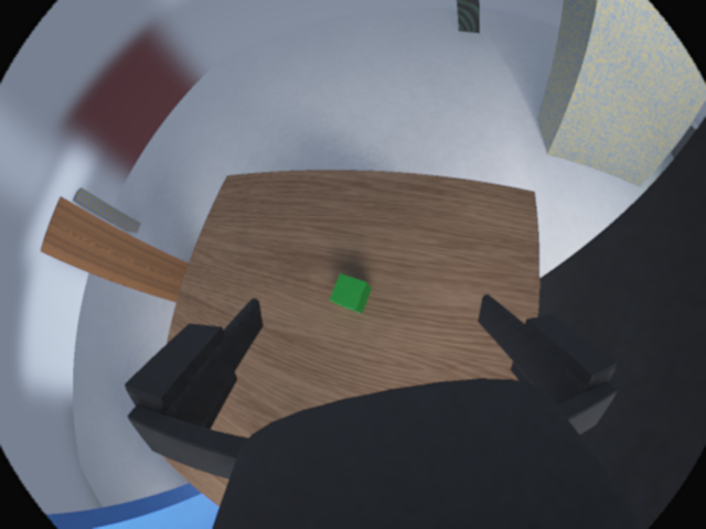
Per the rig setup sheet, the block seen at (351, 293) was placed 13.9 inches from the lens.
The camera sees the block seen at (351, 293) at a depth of 13.9 inches.
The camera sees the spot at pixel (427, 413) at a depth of 0.9 inches.
